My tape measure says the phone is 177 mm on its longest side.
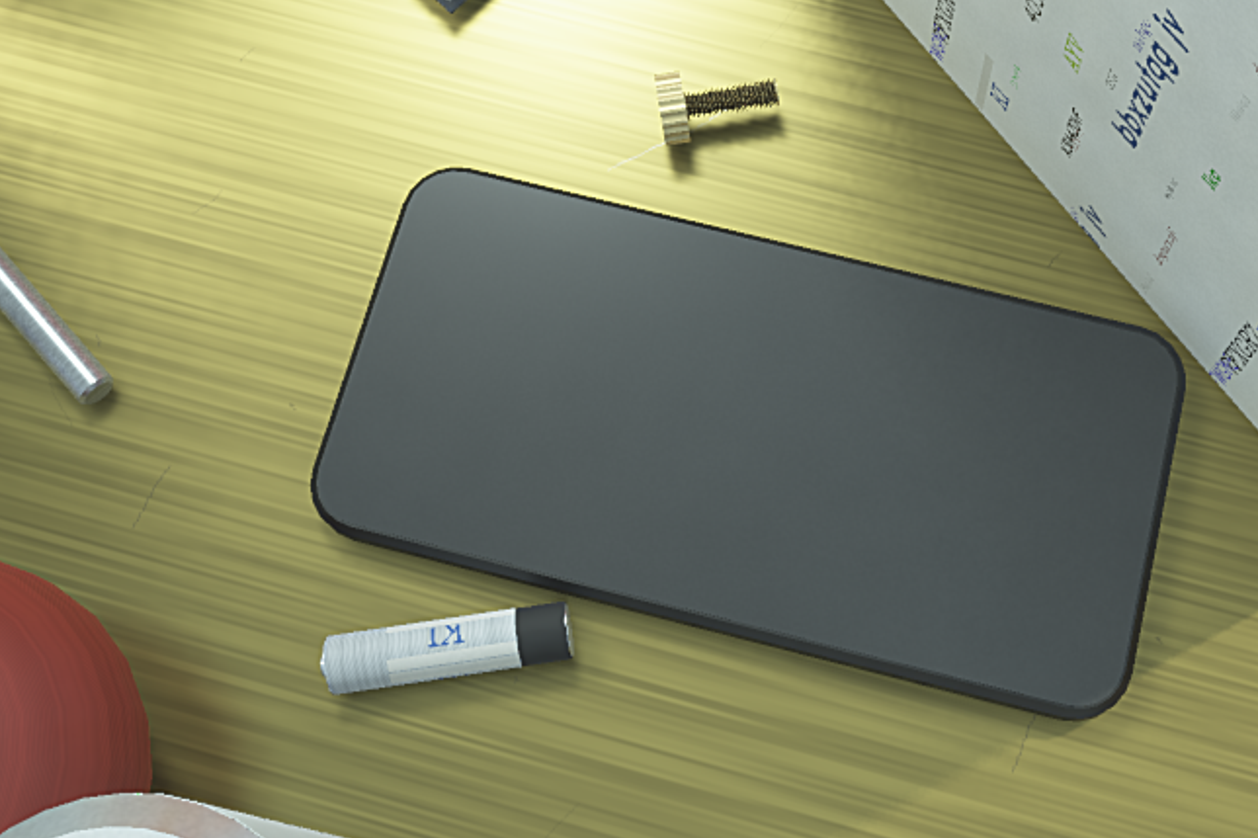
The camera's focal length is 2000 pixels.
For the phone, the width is 86 mm.
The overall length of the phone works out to 177 mm.
